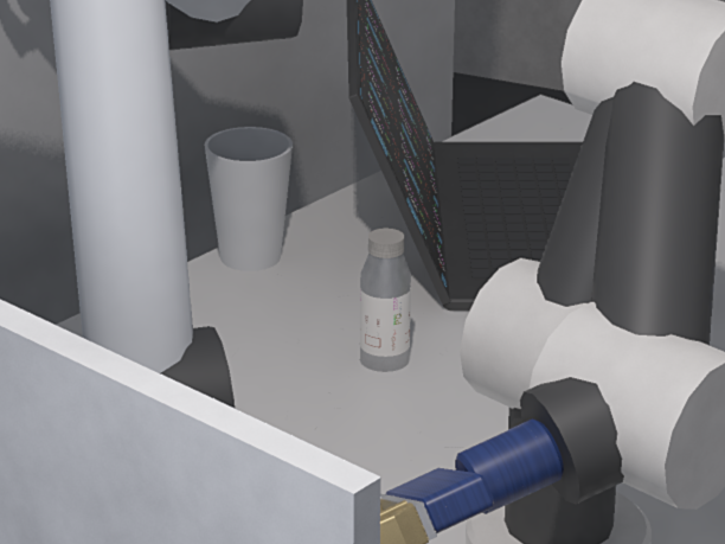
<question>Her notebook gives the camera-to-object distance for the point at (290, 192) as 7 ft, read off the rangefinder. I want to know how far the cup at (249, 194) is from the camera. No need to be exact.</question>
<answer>6 ft.</answer>
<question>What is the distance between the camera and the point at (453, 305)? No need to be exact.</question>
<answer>6 ft.</answer>
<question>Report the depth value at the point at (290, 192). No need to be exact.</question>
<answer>7 ft.</answer>
